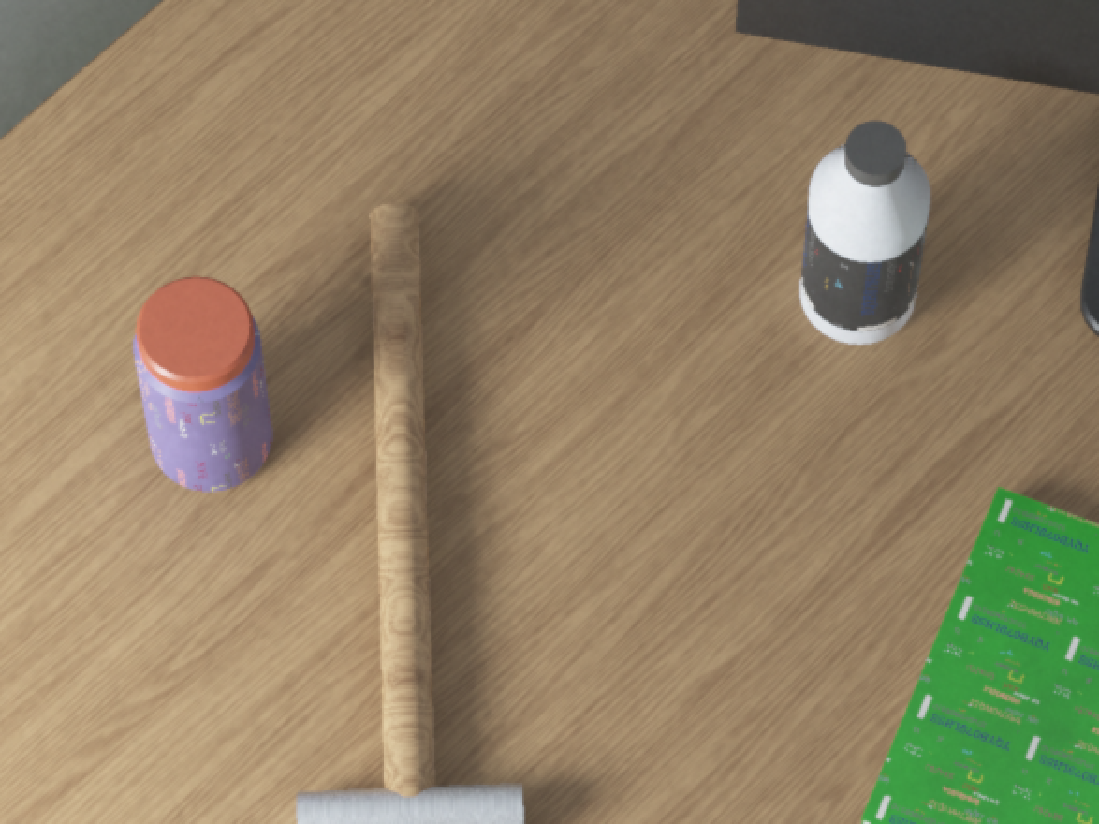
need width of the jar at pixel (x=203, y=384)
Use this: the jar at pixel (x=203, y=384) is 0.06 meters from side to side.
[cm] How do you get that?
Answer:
Actual size ≈ 6.0 cm (from the question)
Answer: 6.0 cm
